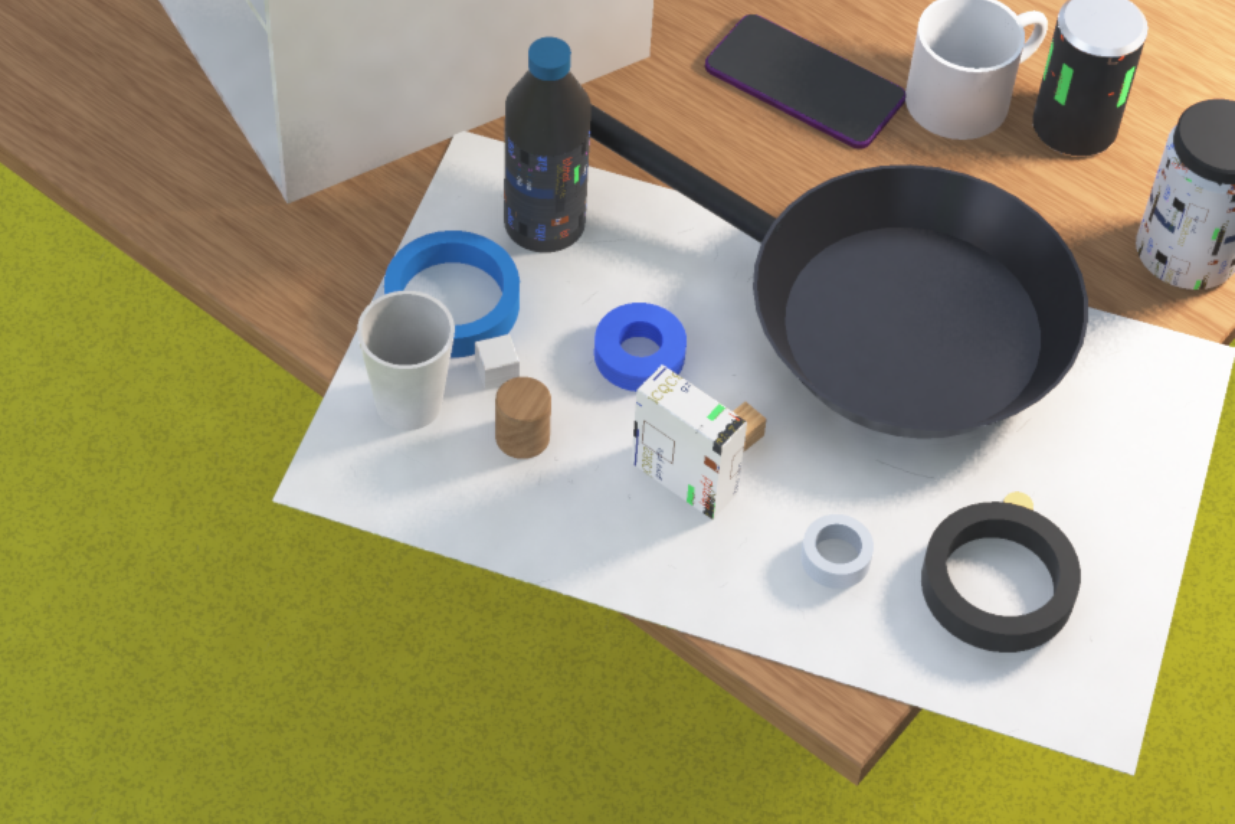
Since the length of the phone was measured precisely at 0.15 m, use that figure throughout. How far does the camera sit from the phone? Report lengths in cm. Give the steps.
Physical size: about 15.0 cm (your figure)
Endpoints: (723, 40), (887, 122)
Size in pixels = sqrt((887 - 723)^2 + (122 - 40)^2) = 183 px
Focal length: about 2600 px
Depth = focal length * physical size / size in pixels = 2600 * 15.0 / 183 = 213.1 cm
